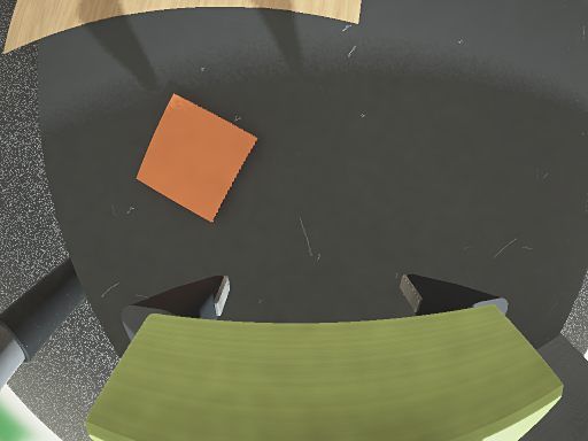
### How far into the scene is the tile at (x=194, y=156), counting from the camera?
154 mm or so.

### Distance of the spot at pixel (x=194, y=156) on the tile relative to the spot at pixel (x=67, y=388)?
About 2784 mm apart.

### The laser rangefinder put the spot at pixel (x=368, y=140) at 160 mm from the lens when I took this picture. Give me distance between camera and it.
You said it's 160 mm.

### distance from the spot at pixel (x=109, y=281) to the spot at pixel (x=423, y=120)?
Straight line: 282 mm.

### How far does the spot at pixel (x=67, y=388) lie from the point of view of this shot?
1353 mm.

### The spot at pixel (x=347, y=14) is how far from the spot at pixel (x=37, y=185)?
It comes to 1424 mm.

